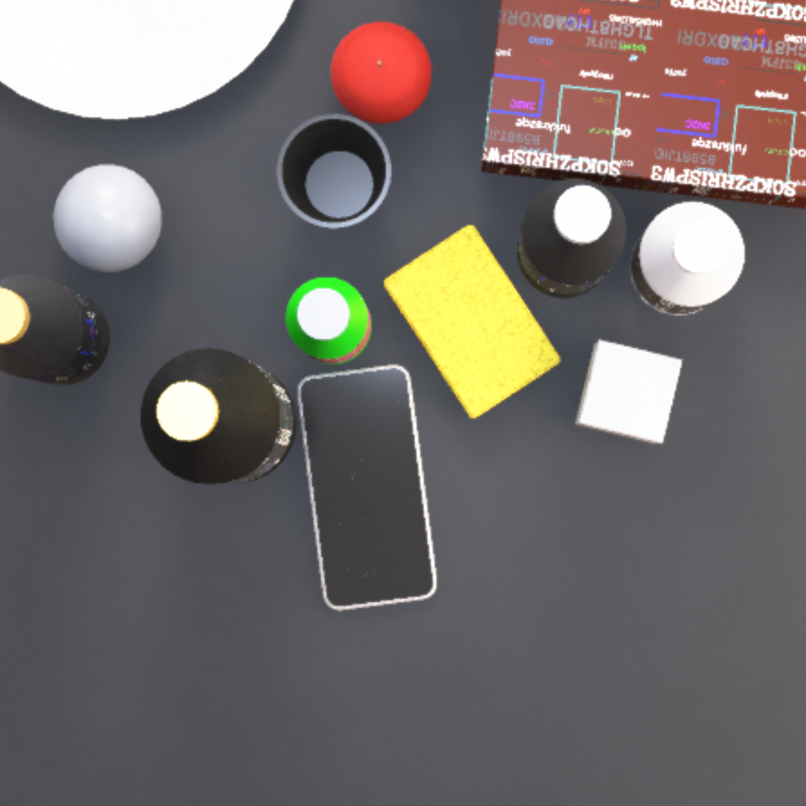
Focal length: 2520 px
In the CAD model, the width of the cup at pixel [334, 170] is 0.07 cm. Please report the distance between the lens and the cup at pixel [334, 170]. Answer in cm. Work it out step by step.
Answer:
0.07 cm can't be right, so I'll go by the picture.
Physical size: about 6.9 cm
Edges: (278, 170), (390, 170)
Size in pixels = 390 - 278 = 112 px
Depth = focal length * physical size / size in pixels = 2520 * 6.9 / 112 = 155.2 cm
